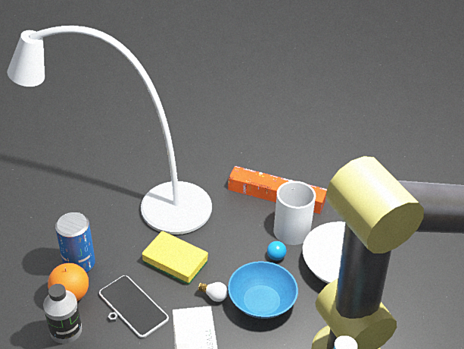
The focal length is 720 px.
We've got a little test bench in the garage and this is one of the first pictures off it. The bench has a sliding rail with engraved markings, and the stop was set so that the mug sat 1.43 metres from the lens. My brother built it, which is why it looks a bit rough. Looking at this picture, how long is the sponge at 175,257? 0.12 metres.
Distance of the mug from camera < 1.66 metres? Yes.
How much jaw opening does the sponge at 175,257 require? 0.08 metres
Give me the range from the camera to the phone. It's 1.36 metres away.
